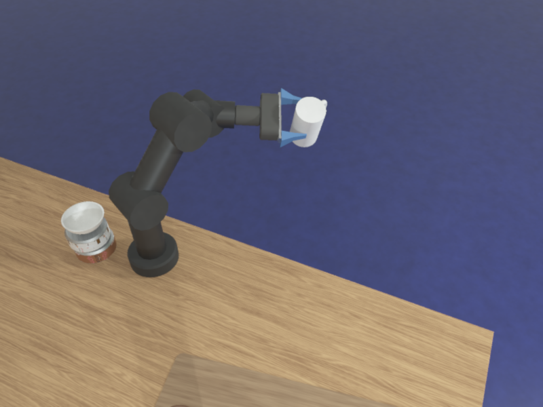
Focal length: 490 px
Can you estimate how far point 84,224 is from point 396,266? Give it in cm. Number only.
140

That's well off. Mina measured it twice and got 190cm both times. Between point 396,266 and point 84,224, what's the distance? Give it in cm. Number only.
190

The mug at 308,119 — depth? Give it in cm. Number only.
140.6

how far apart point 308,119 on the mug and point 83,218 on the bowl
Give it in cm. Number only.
69.6

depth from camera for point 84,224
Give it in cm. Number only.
135.7

